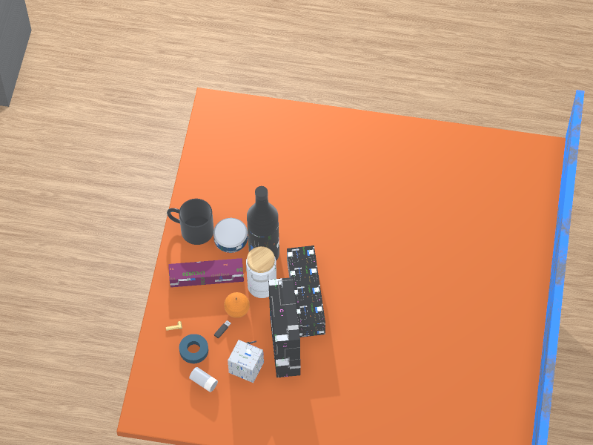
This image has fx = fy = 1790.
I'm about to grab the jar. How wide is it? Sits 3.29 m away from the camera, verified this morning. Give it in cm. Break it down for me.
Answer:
Depth ≈ 329.0 cm (from the question)
Opposite edges: (247, 272), (276, 272)
Span in pixels = 276 - 247 = 29 px
Actual span = depth · span in pixels / focal length = 329.0 · 29 / 1790 = 5.3 cm
